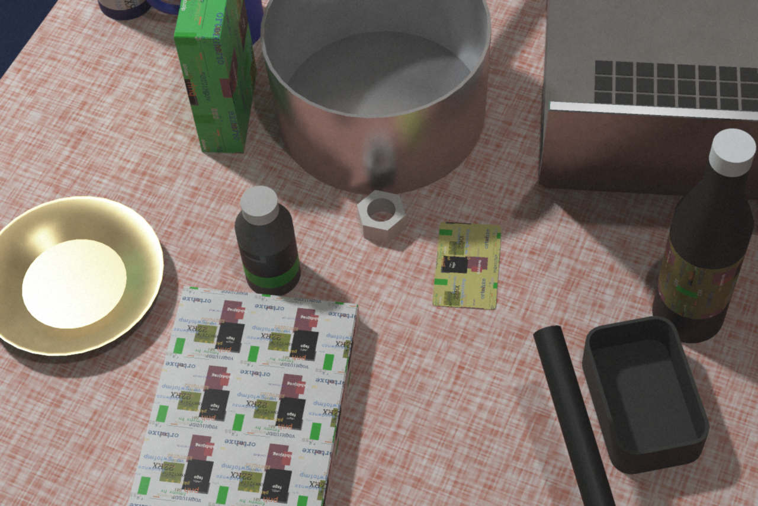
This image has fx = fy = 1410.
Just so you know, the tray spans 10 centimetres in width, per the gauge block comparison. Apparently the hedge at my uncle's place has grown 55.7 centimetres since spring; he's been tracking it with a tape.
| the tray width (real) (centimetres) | 10 |
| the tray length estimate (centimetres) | 15.2 |
